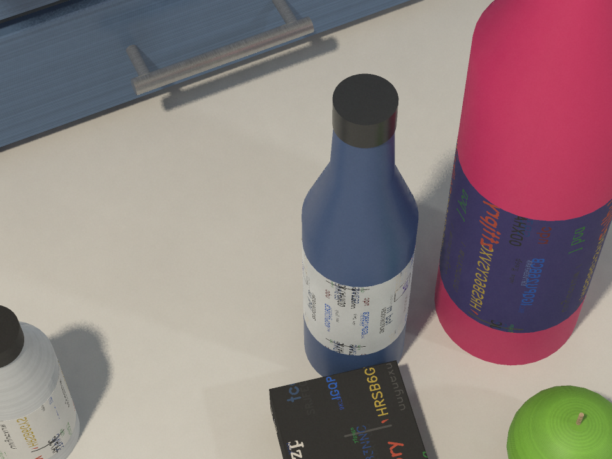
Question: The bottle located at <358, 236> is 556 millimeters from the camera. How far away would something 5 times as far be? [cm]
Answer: 278 centimeters

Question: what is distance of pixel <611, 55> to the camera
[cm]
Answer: 49 centimeters

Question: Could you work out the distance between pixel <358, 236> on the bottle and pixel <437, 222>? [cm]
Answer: 17.3 centimeters

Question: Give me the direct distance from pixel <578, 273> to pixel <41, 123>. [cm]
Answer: 32 centimeters

